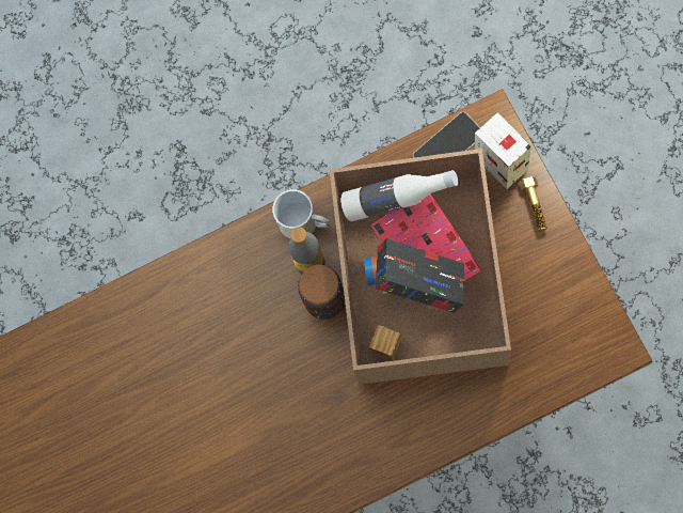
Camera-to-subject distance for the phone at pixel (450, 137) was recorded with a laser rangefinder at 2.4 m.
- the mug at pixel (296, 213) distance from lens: 2.39 m
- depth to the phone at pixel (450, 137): 2.4 m
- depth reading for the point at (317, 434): 2.32 m
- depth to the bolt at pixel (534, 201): 2.35 m
